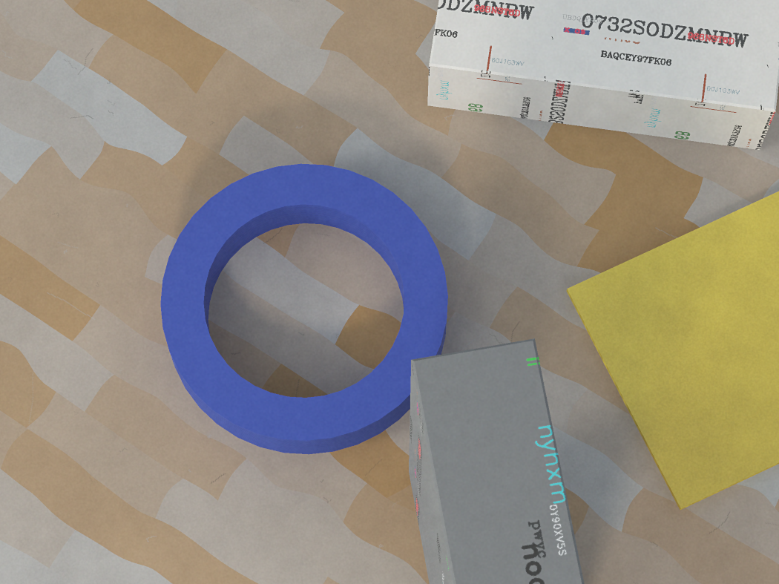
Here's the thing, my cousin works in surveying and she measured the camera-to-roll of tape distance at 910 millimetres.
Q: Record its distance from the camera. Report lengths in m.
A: 0.91 m
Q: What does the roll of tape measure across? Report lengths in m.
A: Roughly 0.103 m
